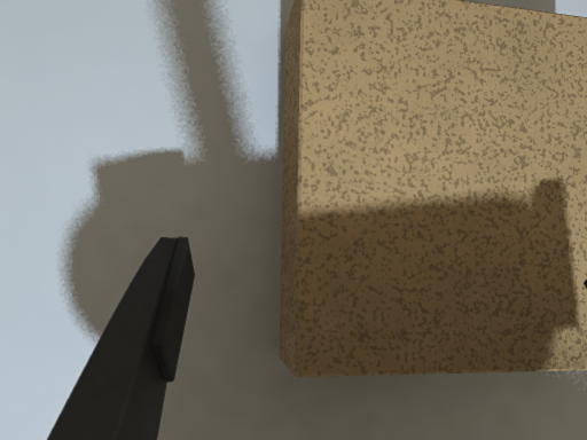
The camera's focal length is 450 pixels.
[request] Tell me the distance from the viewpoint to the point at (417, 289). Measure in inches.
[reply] About 4.9 in.
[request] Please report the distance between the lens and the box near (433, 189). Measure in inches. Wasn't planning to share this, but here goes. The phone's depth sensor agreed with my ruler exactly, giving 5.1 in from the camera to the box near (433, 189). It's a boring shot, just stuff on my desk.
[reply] 5.1 in.
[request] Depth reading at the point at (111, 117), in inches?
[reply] About 5.6 in.
